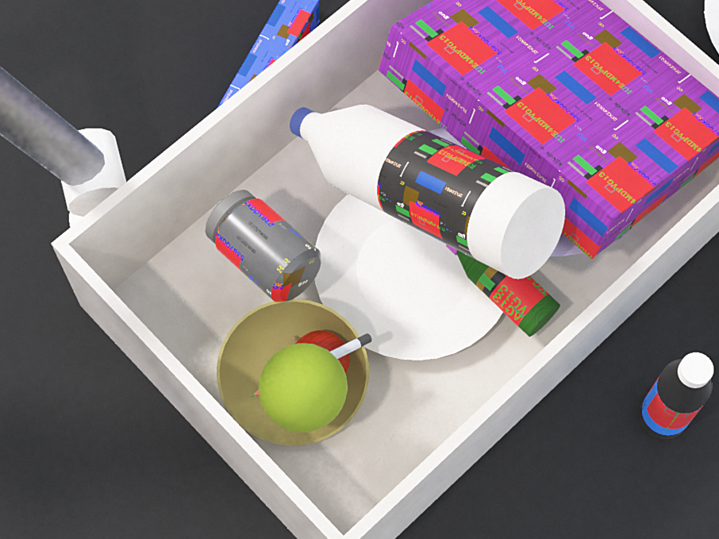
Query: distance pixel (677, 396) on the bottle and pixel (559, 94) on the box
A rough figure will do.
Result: Somewhere around 31 cm.
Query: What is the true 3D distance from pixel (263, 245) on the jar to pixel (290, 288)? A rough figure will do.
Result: The distance is about 5 cm.
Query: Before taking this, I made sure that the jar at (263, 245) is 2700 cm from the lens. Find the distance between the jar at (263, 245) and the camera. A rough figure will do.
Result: 2700 cm can't be right. It looks like about 143 cm.
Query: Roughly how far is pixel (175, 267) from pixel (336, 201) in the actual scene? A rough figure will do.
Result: About 19 cm apart.
